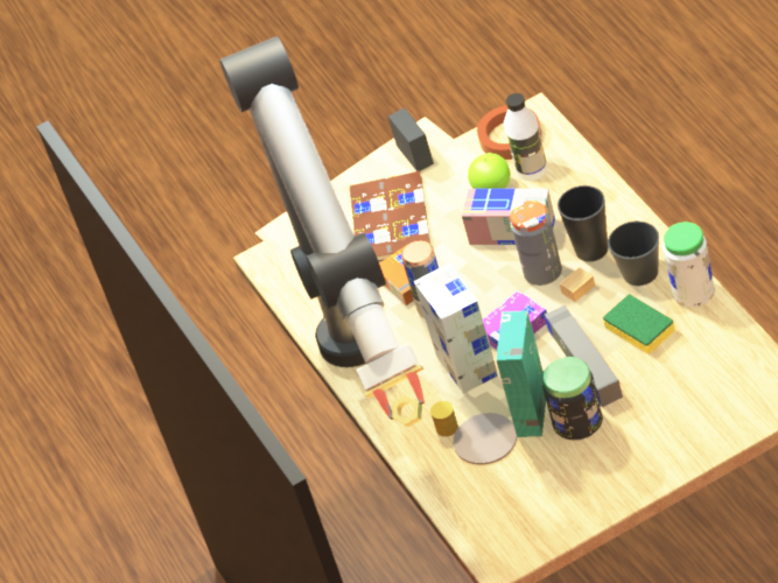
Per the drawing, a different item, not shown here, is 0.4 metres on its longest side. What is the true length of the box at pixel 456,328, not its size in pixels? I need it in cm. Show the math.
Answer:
Depth ~ 463.8 cm
Opposite edges: (439, 269), (474, 388)
Size in the image = sqrt((474 - 439)**2 + (388 - 269)**2) = 124 px
Focal length ~ 3020 px
Physical size = depth * size in the image / focal length = 463.8 * 124 / 3020 = 19.0 cm
